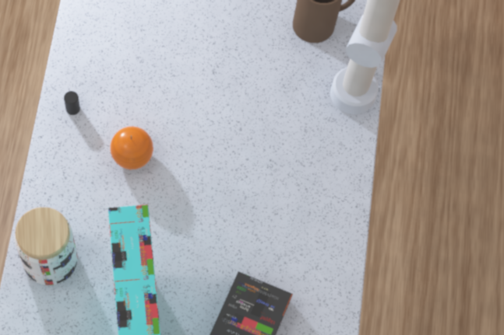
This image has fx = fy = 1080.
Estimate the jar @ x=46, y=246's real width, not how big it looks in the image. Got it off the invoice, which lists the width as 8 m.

That 8 m doesn't fit this picture. I'd estimate 8 centimetres.

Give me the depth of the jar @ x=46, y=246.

157 centimetres

